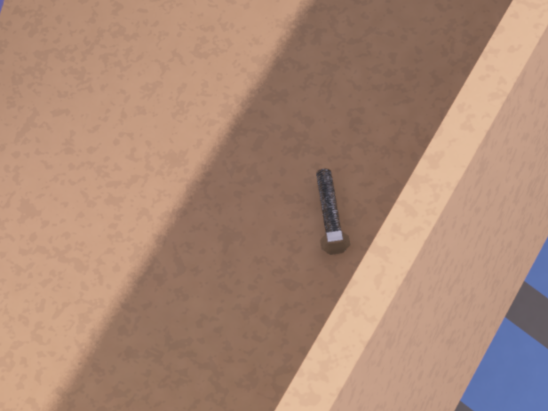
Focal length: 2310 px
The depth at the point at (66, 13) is 0.46 m.
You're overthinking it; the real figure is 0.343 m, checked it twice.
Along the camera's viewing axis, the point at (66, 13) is 0.343 m out.
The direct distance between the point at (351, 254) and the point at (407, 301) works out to 0.059 m.
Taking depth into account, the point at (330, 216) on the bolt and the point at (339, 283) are 0.01 m apart.
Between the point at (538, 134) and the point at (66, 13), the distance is 0.086 m.
